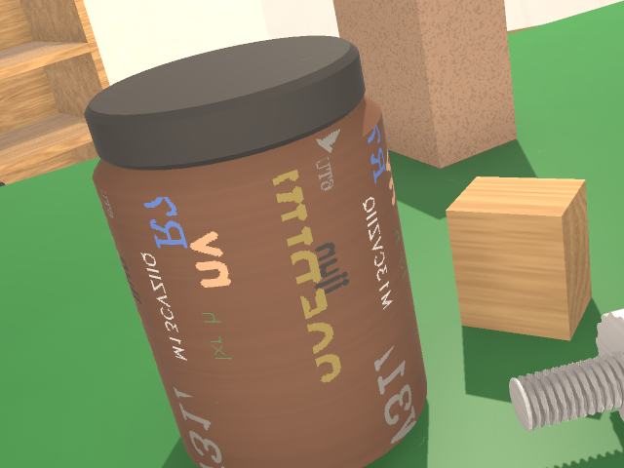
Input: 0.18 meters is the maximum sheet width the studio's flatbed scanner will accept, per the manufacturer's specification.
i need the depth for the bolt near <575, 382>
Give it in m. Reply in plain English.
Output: The bolt near <575, 382> sits 0.211 meters from the camera.
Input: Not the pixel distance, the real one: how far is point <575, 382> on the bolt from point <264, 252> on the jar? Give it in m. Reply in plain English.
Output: Point <575, 382> on the bolt and point <264, 252> on the jar are 0.096 meters apart.
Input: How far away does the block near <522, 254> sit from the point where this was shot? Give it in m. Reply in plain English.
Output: The camera is separated from the block near <522, 254> by 0.264 meters.
